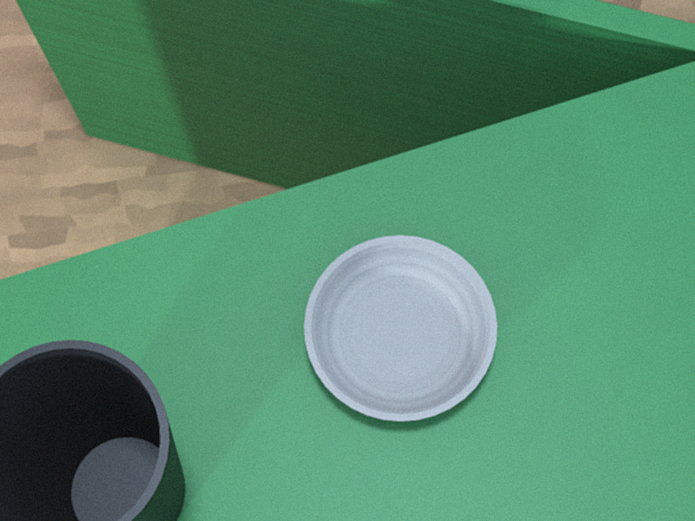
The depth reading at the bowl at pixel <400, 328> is 548mm.
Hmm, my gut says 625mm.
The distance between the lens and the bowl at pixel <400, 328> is 548mm.
